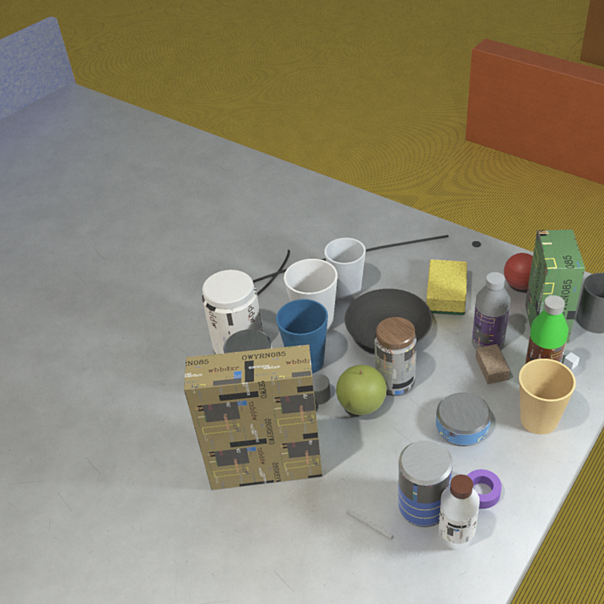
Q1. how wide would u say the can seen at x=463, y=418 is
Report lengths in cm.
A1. 8.2 cm wide.

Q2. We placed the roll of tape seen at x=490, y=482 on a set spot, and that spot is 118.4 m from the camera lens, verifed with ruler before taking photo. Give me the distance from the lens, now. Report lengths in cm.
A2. 118.4 m can't be right. It looks like about 118.4 cm.

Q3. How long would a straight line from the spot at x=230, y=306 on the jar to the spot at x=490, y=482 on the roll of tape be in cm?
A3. Around 48.8 cm, point to point.

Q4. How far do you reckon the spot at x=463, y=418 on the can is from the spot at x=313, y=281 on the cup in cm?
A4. I get 37.6 cm.

